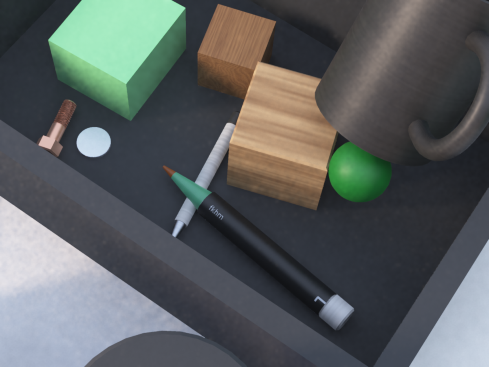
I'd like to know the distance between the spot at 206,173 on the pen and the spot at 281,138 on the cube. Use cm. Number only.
5.8
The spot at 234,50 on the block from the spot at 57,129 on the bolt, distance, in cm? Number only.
10.7
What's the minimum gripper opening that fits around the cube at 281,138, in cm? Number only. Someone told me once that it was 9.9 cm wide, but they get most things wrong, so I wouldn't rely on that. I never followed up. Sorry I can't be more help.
5.1
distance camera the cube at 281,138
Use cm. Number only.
49.2
